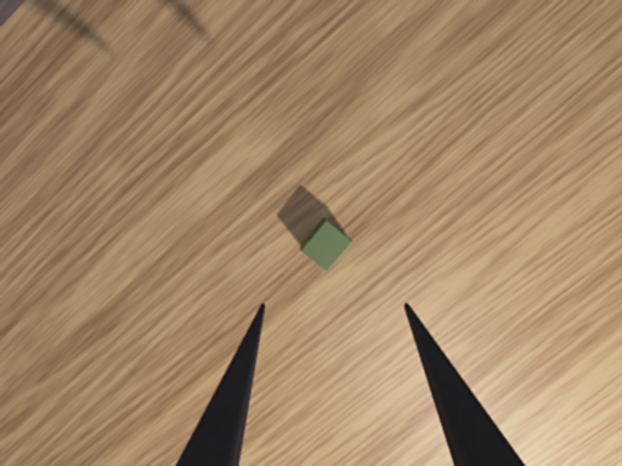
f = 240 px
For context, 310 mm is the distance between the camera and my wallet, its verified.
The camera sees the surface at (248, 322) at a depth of 251 mm.
